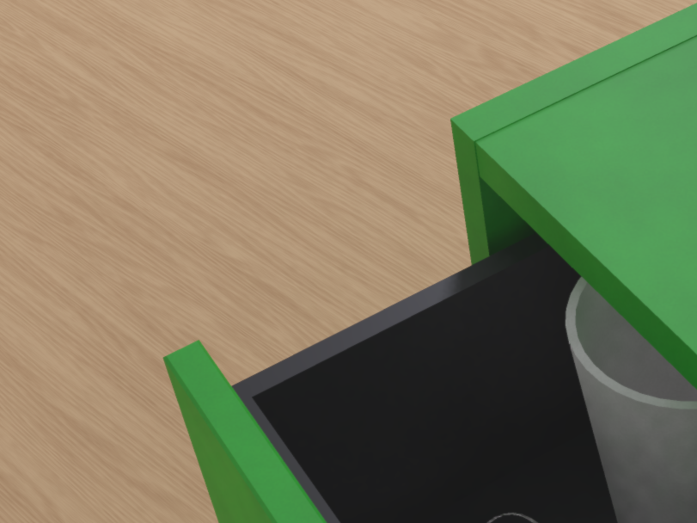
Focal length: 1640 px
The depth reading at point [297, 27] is 42.7 inches.
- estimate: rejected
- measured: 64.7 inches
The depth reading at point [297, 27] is 64.7 inches.
